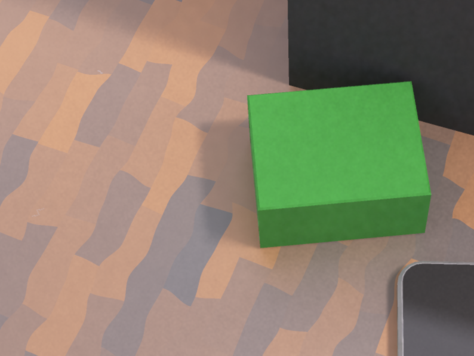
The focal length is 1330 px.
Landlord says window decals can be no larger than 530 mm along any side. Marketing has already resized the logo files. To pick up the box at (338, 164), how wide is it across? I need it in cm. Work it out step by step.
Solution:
Distance from the camera ≈ 54.3 cm
Edges: (253, 171), (424, 155)
Span in the image = √((424 - 253)² + (171 - 155)²) = 172 px
Actual span = distance from the camera × span in the image / focal length = 54.3 × 172 / 1330 = 7.0 cm
